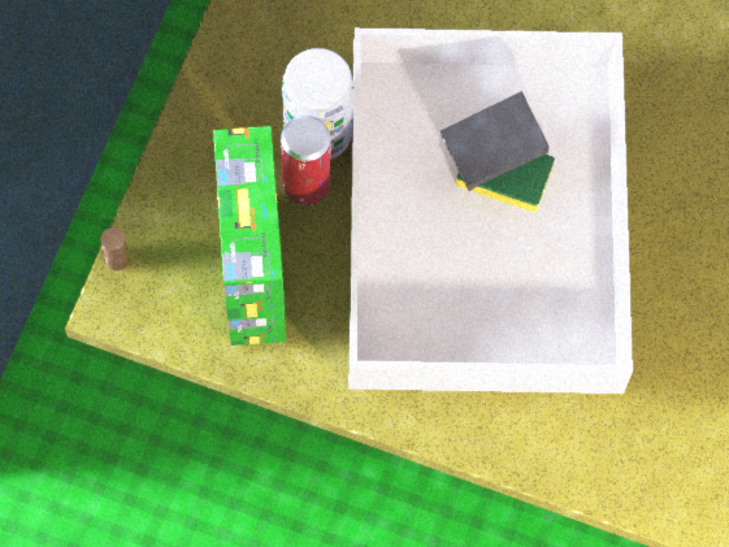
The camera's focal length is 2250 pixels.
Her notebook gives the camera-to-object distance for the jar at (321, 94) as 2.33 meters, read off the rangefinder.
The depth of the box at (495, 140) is 2.38 meters.
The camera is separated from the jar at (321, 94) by 2.33 meters.
